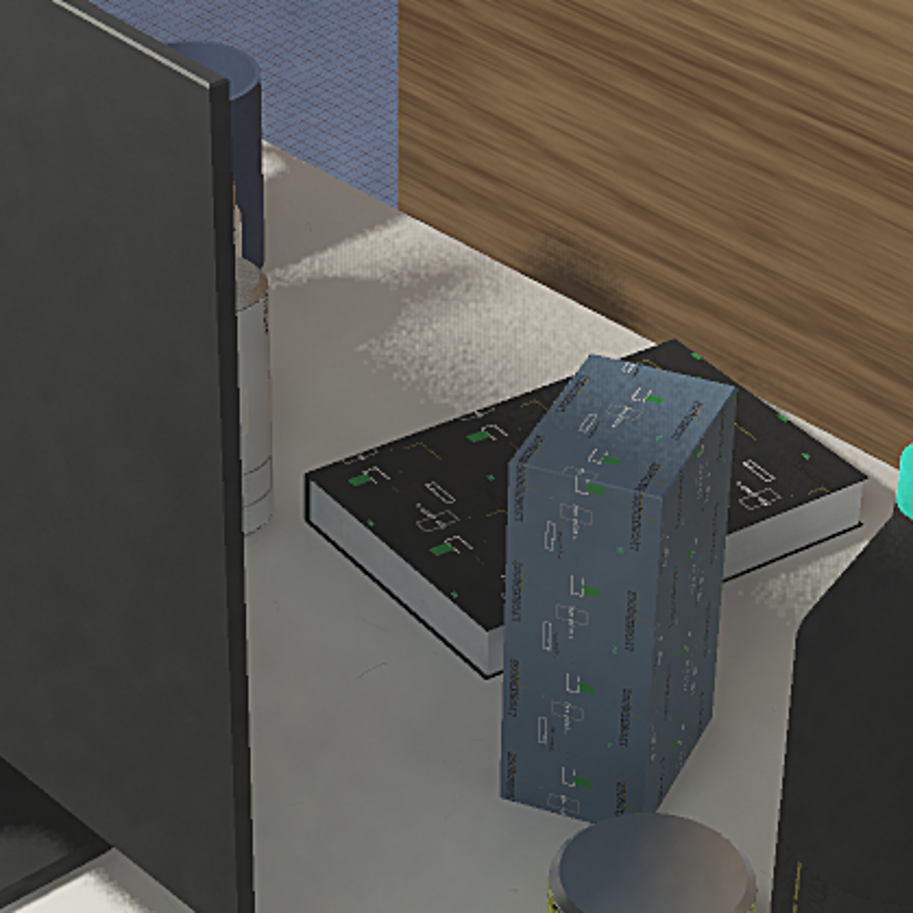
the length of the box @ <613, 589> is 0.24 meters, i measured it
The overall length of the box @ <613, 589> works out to 0.24 meters.
